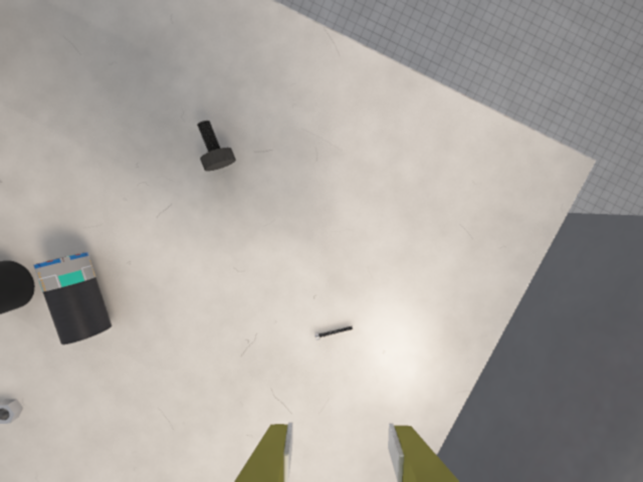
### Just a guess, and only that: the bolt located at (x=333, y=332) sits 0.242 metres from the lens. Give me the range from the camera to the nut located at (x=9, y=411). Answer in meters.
~0.27 metres

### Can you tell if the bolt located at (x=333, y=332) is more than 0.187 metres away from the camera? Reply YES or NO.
YES

